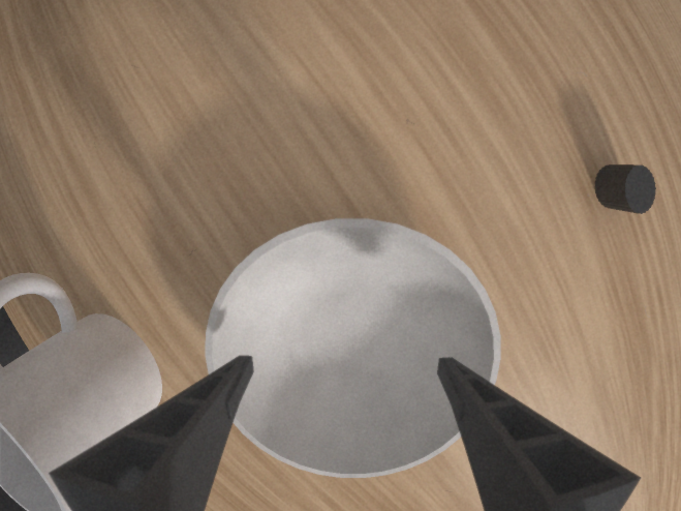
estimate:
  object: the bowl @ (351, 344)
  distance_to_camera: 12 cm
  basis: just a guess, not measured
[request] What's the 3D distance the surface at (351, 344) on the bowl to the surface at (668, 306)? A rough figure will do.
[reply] approx. 20 cm
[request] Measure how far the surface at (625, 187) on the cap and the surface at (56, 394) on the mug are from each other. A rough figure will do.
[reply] approx. 26 cm
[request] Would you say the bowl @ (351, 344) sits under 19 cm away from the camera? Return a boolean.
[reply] true
